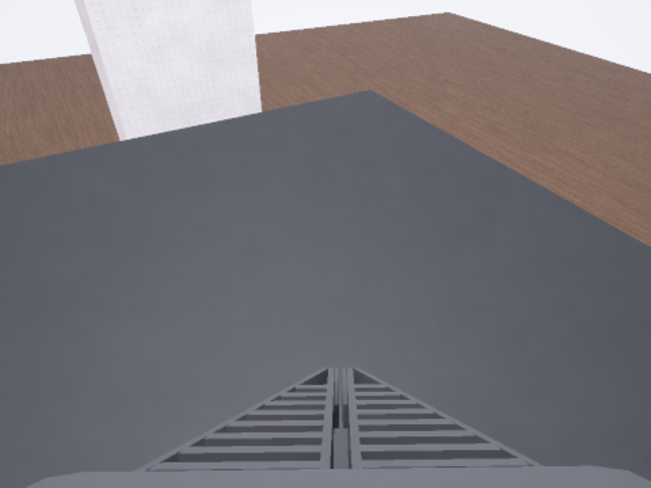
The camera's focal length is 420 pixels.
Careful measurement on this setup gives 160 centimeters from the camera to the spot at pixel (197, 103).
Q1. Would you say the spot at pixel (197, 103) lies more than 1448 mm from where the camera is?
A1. Yes

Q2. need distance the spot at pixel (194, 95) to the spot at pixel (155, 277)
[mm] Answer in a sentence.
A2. As the crow flies, the spot at pixel (194, 95) to the spot at pixel (155, 277) is 1288 mm.

